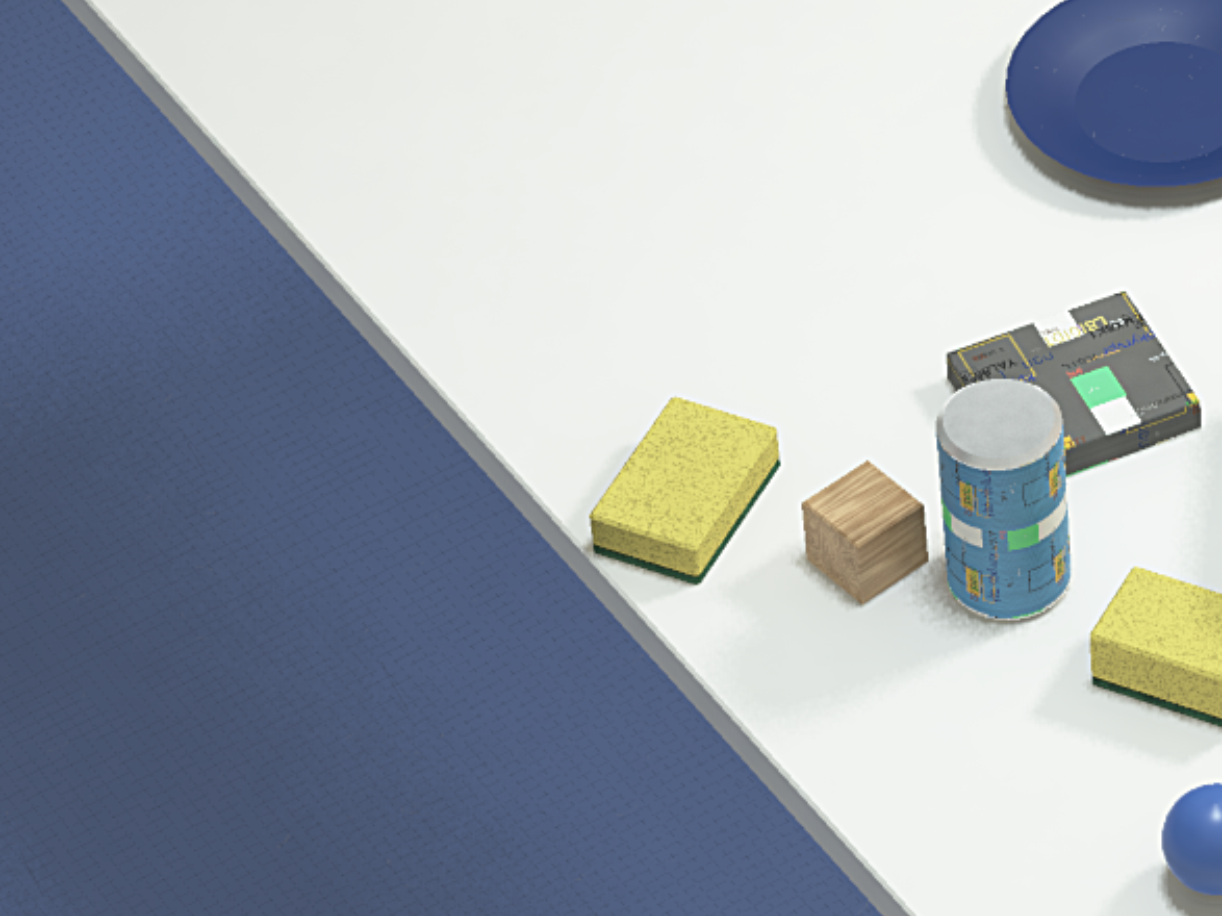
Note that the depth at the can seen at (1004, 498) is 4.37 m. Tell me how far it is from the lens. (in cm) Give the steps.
Depth = 437.0 cm (as stated)
There's nothing to calculate: the depth is 437.0 cm.
